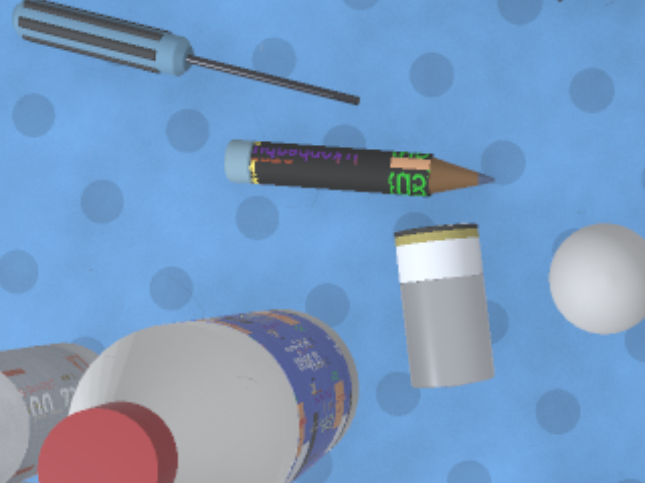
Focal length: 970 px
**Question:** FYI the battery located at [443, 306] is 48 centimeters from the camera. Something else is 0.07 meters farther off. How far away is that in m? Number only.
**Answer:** 0.55

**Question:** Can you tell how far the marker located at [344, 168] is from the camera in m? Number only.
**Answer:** 0.514

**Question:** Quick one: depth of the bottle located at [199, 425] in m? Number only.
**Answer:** 0.357

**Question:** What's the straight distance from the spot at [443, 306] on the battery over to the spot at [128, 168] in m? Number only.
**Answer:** 0.199

